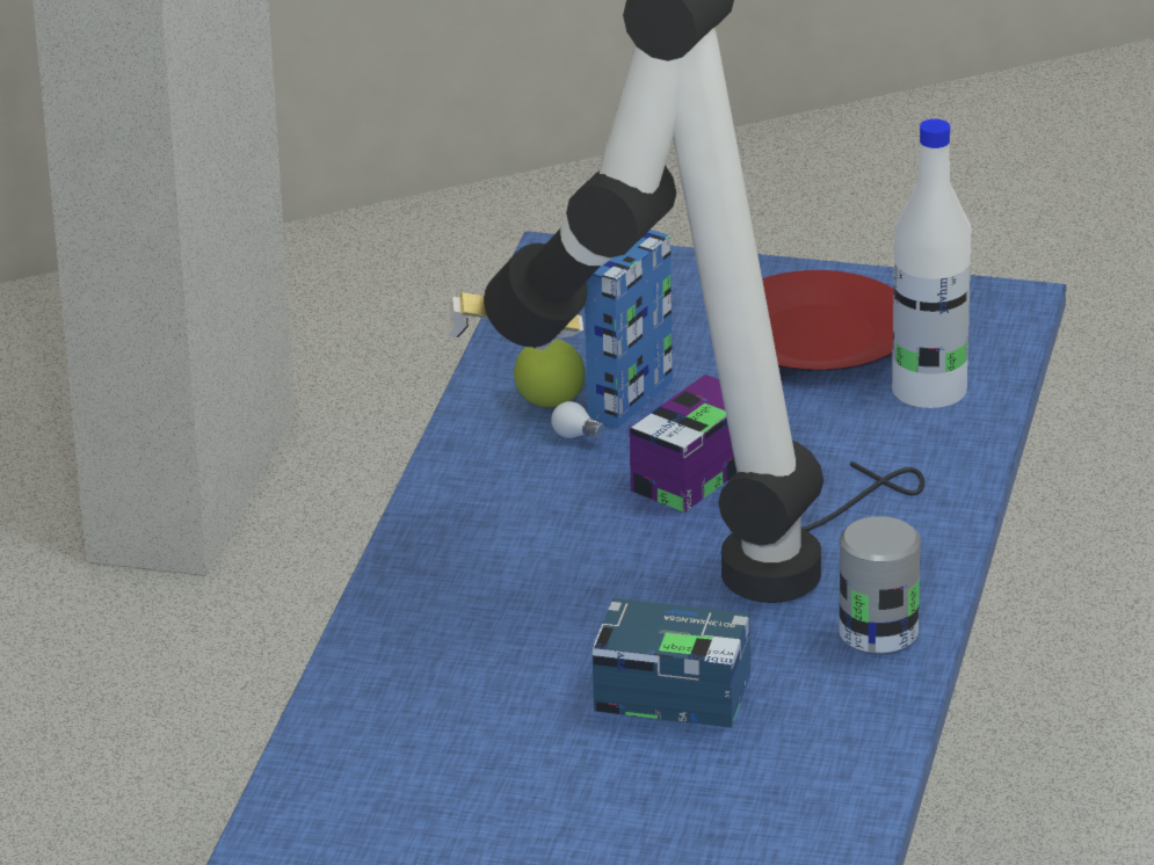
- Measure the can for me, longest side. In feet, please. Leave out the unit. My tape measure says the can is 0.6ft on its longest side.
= 0.6
